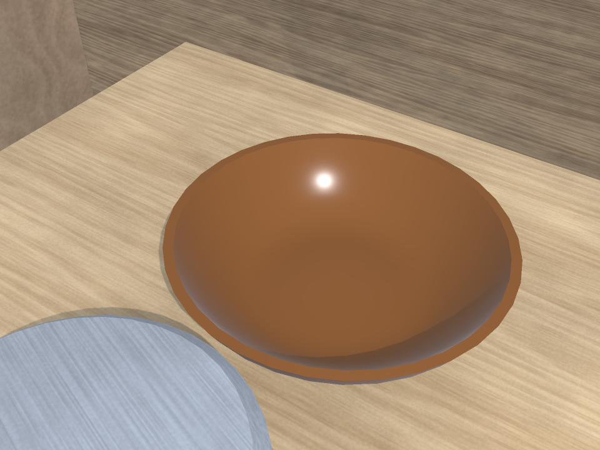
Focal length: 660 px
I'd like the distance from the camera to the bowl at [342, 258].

~9 inches

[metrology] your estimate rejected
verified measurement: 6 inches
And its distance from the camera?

6 inches

